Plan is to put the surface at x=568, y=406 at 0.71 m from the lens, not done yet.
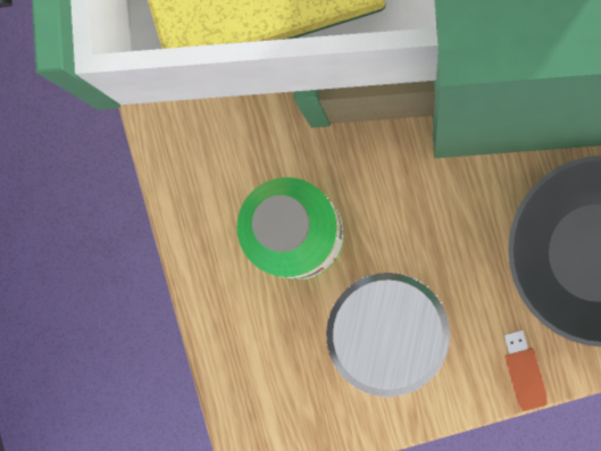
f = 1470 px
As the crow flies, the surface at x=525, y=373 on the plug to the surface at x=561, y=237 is 0.085 m.
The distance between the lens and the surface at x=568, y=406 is 1.619 m.
